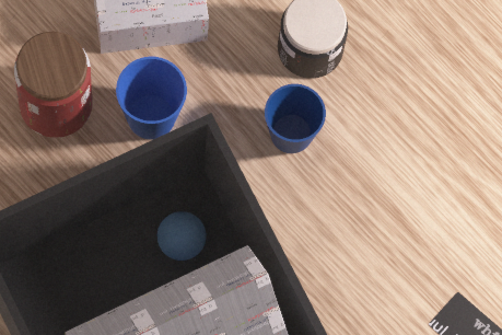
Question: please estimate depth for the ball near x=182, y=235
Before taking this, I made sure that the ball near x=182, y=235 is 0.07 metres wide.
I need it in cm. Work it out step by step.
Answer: Real size = 7.0 cm (your figure)
Edges: (158, 235), (205, 235)
Size in the image = 205 − 158 = 47 px
Focal length ≈ 2490 px
Distance from the camera = focal length × real size / size in the image = 2490 × 7.0 / 47 = 370.9 cm
